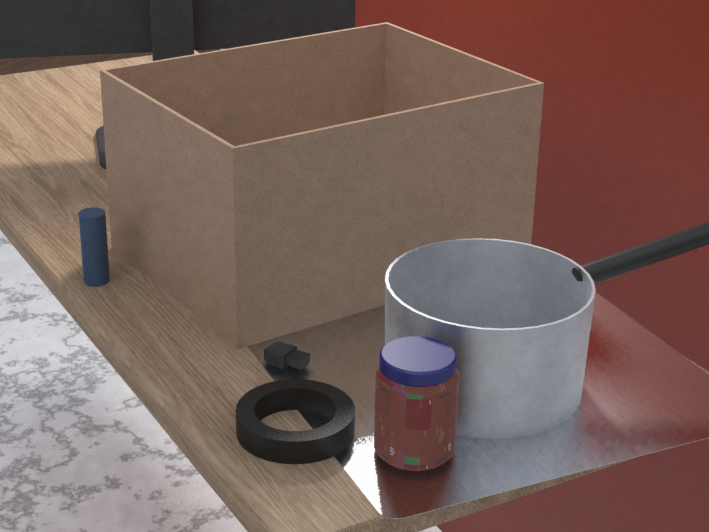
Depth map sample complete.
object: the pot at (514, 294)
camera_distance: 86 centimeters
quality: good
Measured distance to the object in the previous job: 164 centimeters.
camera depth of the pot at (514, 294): 86 centimeters.
